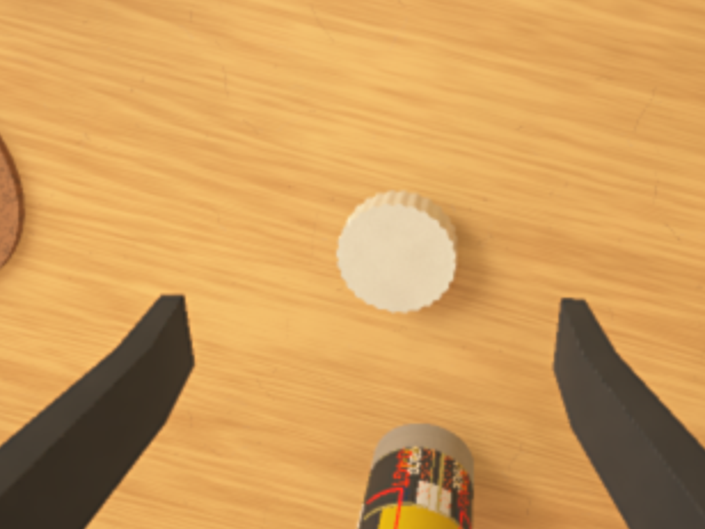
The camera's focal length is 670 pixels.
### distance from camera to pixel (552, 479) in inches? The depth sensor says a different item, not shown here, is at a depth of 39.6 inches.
11.6

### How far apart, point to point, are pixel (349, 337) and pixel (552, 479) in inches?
4.4

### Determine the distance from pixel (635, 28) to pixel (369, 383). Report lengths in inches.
6.9

